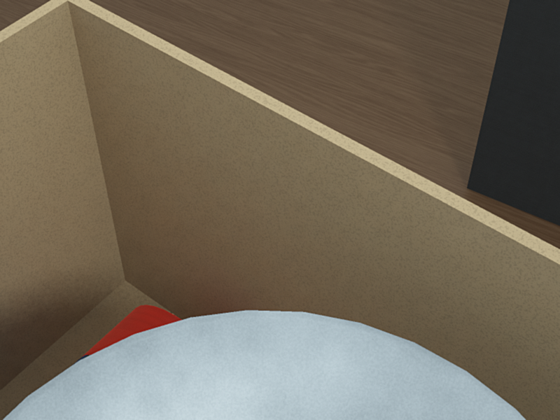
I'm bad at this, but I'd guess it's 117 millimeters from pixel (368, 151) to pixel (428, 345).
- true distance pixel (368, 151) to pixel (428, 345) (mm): 101
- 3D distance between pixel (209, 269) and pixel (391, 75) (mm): 1729
